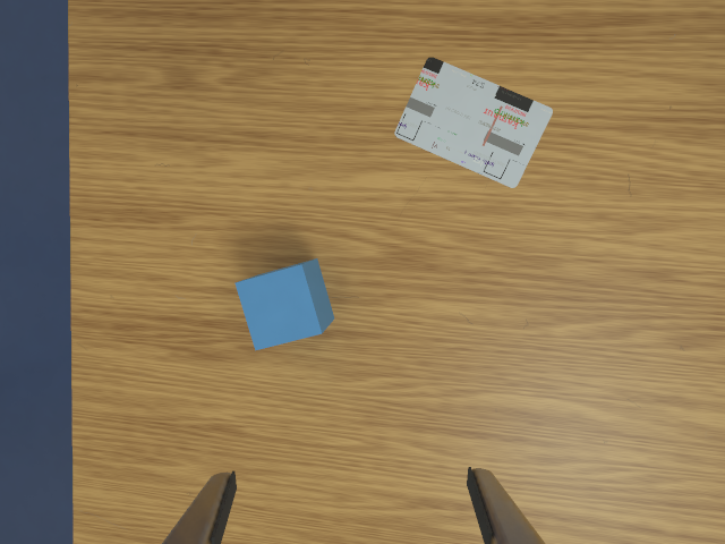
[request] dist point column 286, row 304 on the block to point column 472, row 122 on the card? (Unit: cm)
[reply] Around 16.4 centimeters
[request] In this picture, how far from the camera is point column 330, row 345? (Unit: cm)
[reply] Around 33 centimeters
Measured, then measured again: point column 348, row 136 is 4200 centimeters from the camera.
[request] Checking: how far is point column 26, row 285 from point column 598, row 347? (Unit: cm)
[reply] Around 127.3 centimeters
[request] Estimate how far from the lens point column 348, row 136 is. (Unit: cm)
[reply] 4200 centimeters can't be right. It looks like about 31.3 centimeters.
